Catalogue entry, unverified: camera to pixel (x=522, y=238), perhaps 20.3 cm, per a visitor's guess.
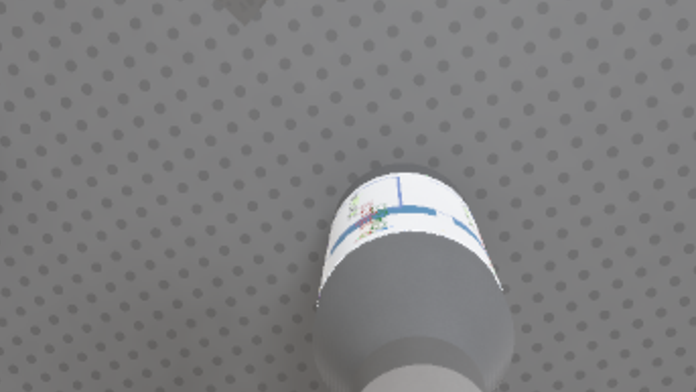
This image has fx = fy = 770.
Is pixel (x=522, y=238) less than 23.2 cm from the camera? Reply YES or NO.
NO

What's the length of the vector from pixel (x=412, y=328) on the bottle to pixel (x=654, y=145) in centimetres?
about 14.6 cm

